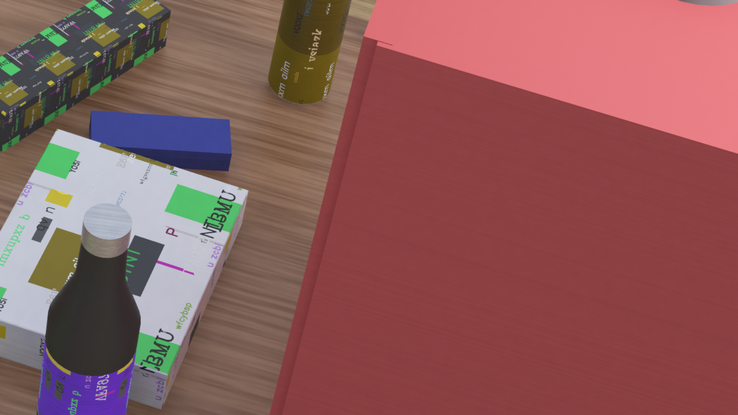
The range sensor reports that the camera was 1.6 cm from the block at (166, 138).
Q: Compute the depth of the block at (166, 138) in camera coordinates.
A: It looks closer to 1.594 m, so I'd double-check that 1.6 cm.
